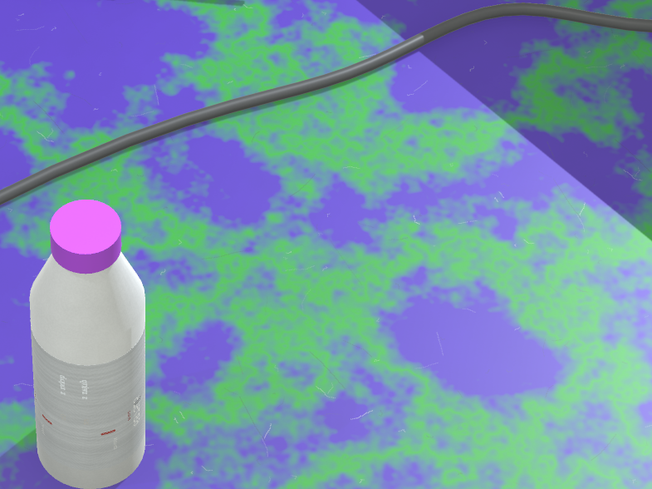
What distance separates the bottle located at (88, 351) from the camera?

~1.24m.

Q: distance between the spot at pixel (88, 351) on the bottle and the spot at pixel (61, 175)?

~0.21m.

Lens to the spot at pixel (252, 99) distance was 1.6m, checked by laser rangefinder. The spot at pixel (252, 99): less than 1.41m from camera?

Nope.

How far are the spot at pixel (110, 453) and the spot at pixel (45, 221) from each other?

~0.18m.

